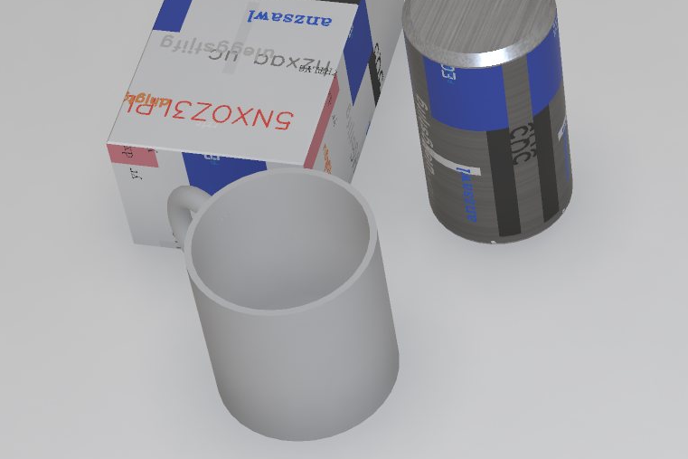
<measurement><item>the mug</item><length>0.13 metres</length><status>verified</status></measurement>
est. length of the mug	0.13 metres
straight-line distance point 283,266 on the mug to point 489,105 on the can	0.13 metres
